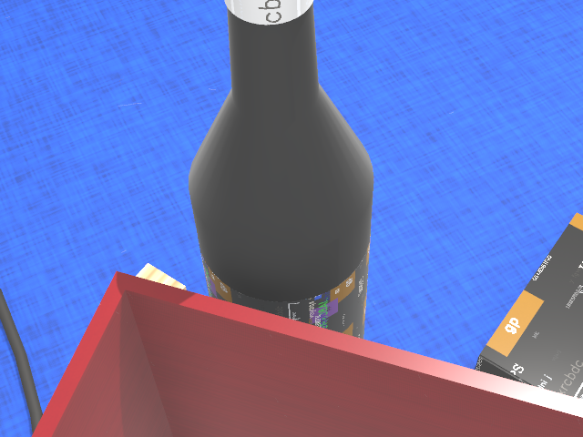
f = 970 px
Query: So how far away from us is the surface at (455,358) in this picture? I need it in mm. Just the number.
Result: 552
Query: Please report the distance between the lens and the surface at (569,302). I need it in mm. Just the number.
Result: 551
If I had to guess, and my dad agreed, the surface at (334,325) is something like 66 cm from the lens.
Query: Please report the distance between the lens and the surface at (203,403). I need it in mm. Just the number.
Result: 456
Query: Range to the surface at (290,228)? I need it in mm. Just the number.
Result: 368
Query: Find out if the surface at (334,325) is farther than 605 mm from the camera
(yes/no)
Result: no
